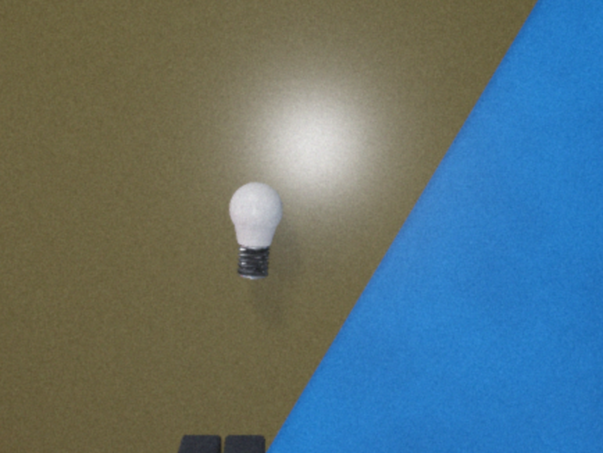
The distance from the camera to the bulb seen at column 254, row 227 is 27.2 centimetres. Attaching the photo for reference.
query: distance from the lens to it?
The camera is 27.2 centimetres from the bulb seen at column 254, row 227.
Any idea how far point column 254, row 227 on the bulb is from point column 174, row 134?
I get 6.3 centimetres.
